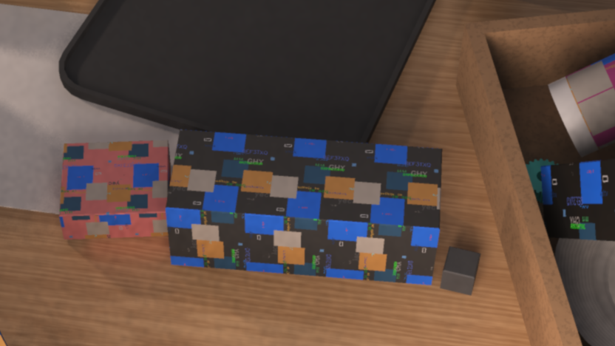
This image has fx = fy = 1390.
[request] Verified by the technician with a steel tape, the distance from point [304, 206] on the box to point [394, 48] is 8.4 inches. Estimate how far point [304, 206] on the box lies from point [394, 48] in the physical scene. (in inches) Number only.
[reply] 8.4
